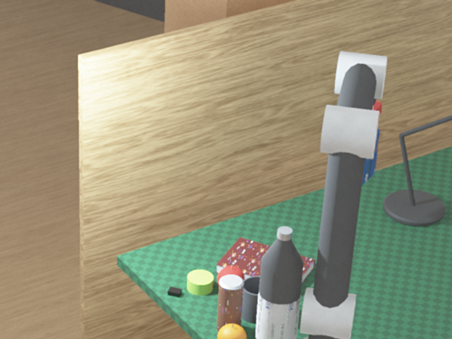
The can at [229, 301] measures 5 centimeters across.
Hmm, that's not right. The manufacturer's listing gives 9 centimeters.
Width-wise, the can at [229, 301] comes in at 9 centimeters.
